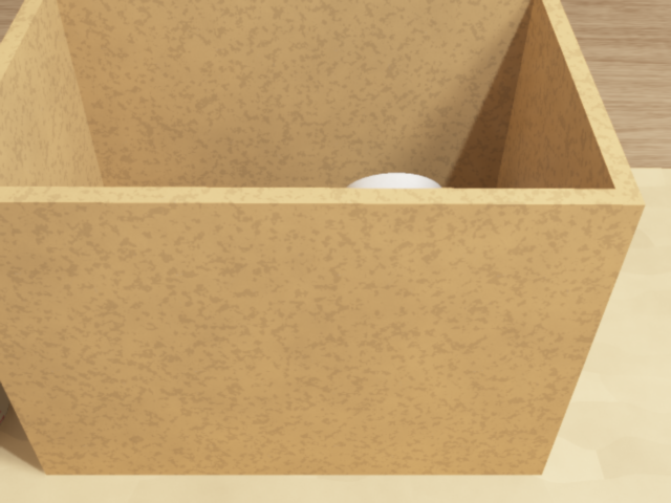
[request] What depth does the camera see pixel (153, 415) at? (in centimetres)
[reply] It's about 43.7cm away.
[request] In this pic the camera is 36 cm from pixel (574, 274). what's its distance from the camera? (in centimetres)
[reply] It's 36cm away.
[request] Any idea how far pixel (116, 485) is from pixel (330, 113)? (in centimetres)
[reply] 26.9cm
